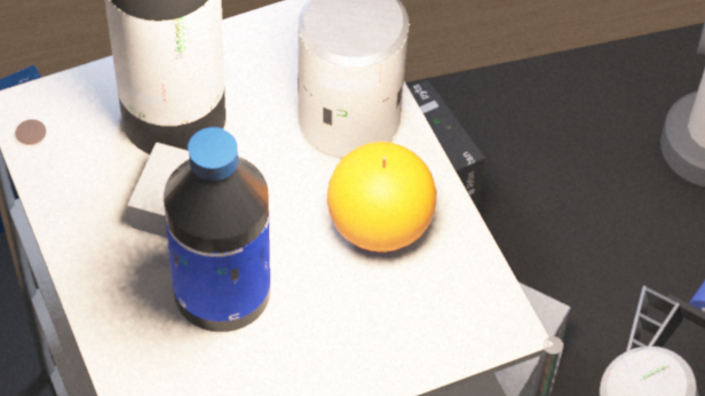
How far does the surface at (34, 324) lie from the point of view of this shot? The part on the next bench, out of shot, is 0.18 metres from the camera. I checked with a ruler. about 1.52 metres
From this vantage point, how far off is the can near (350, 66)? about 1.152 metres
